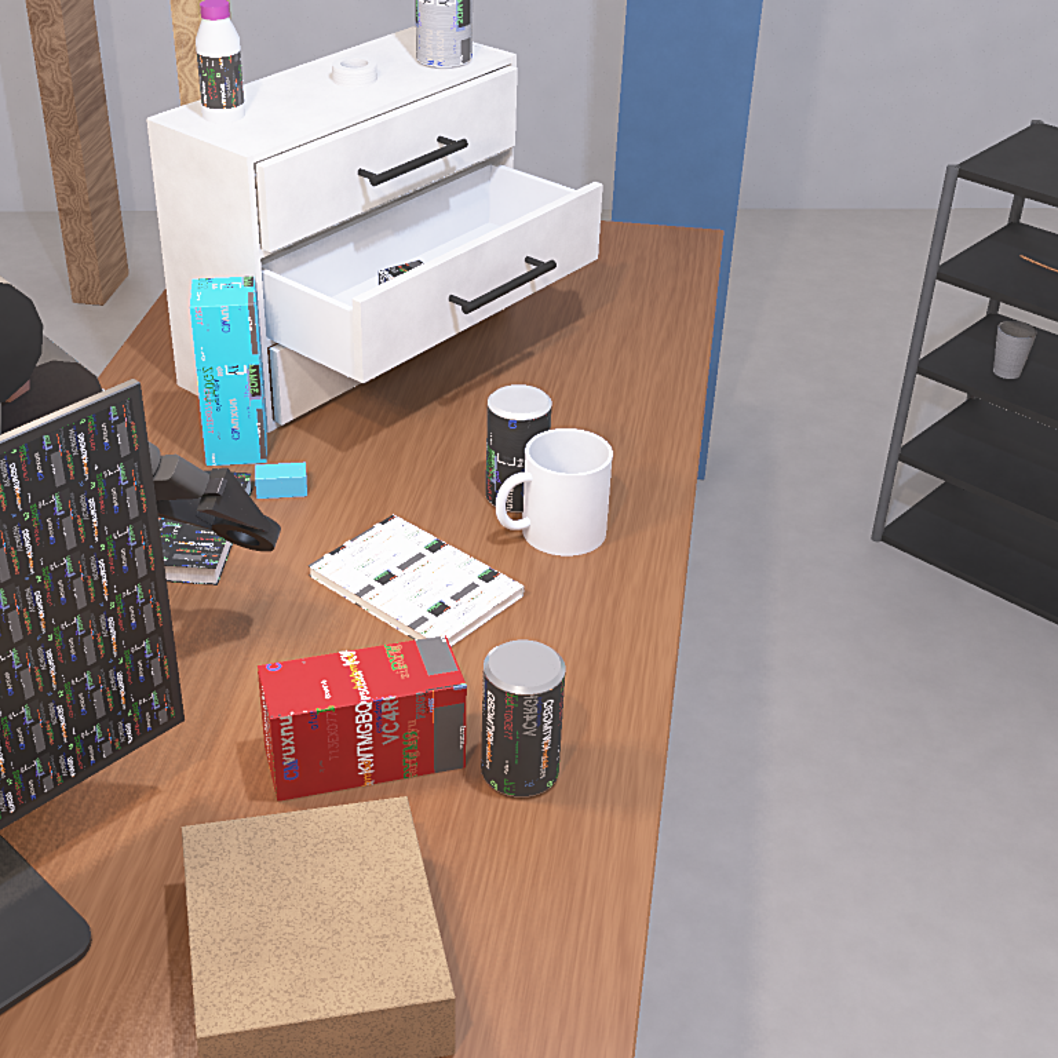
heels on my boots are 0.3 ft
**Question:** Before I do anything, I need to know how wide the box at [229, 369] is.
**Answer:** about 0.2 ft

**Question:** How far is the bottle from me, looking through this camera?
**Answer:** about 5.2 ft

